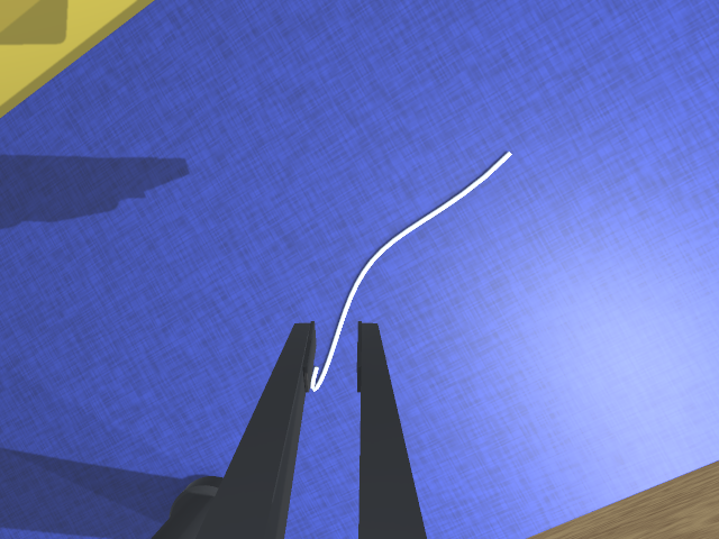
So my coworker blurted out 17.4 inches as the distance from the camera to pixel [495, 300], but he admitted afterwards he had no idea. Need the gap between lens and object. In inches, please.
15.6 inches.
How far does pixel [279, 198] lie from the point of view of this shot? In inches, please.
16.5 inches.
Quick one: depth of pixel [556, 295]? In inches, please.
15.2 inches.
